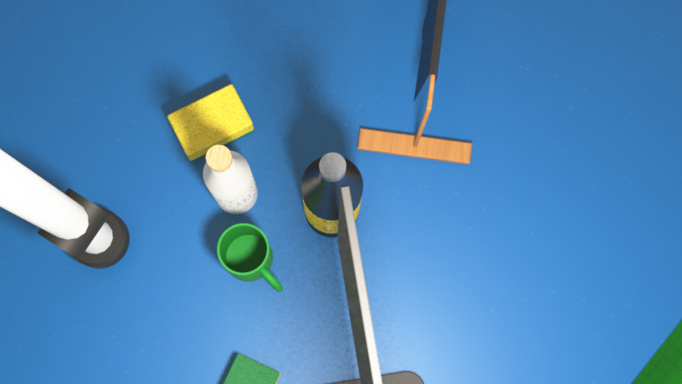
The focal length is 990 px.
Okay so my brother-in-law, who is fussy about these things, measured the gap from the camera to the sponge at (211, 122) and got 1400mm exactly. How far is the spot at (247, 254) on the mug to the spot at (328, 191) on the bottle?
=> 266mm.
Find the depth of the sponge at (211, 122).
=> 1400mm.
